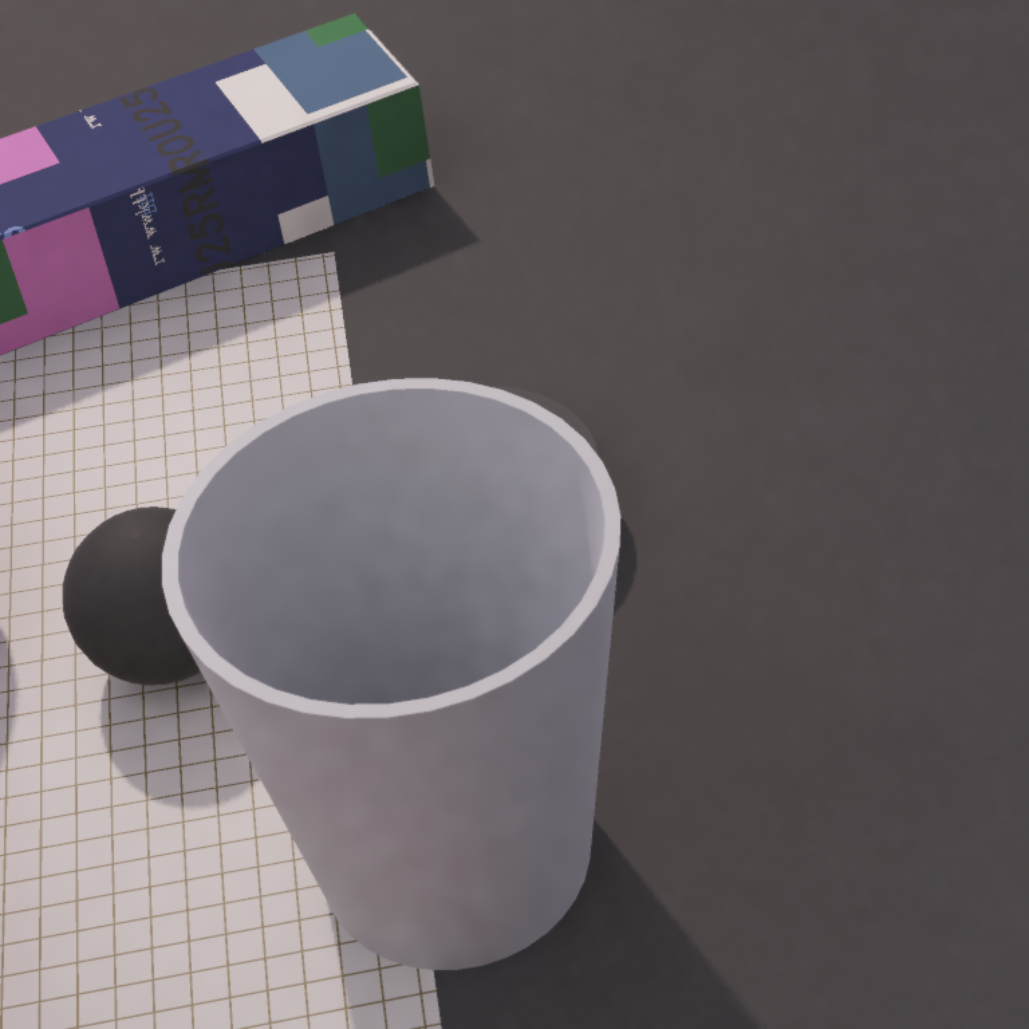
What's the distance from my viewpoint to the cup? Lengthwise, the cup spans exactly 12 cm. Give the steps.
Real size ≈ 12.0 cm (as stated)
Endpoints: (309, 399), (579, 890)
Size in pixels = √((579 - 309)² + (890 - 399)²) = 560 px
Focal length ≈ 2130 px
Depth = focal length × real size / size in pixels = 2130 × 12.0 / 560 = 45.6 cm
